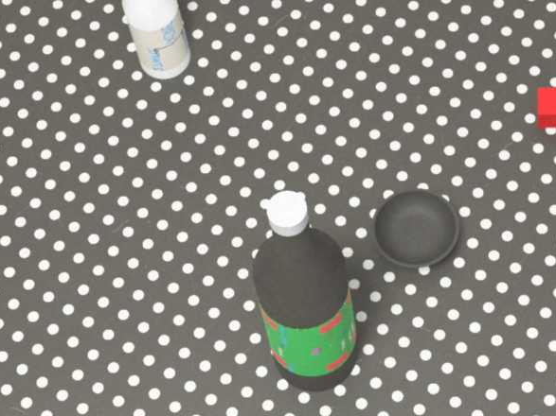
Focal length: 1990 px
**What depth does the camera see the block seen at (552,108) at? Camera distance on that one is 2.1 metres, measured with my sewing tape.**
It's 2.1 metres, as stated.

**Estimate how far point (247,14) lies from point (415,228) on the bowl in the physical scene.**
I get 0.33 metres.

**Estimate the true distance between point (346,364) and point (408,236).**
Straight line: 0.17 metres.

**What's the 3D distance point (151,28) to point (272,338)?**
It comes to 0.38 metres.

